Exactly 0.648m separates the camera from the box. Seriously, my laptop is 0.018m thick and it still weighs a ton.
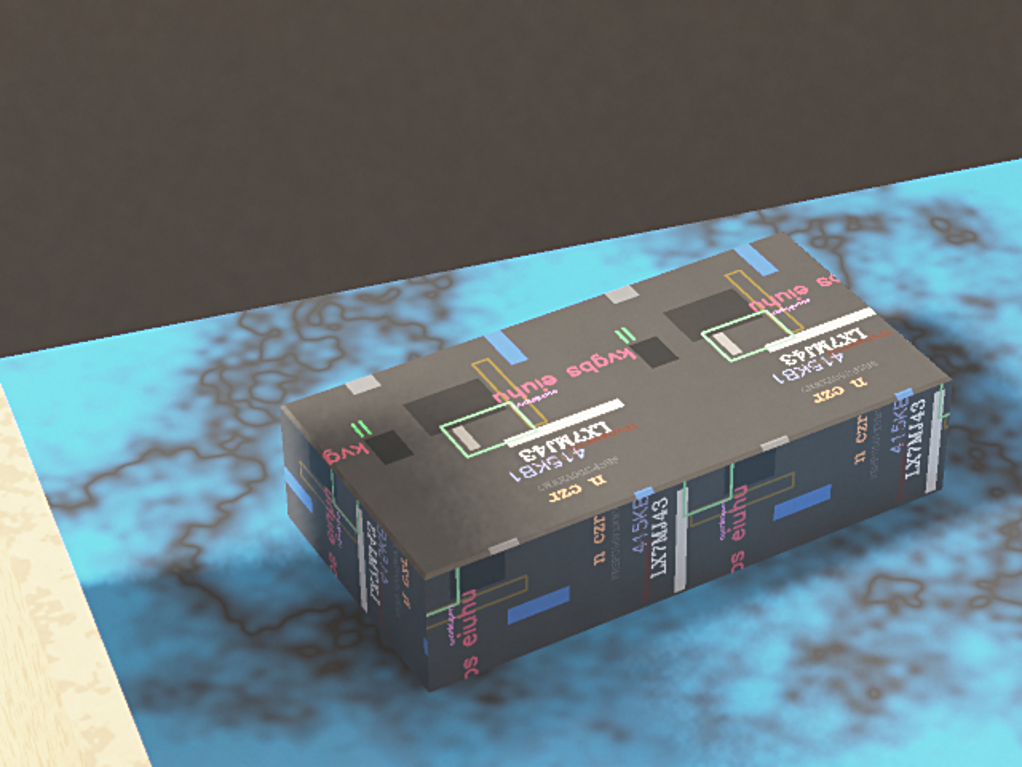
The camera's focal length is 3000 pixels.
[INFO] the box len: 0.139m
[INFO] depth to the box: 0.648m
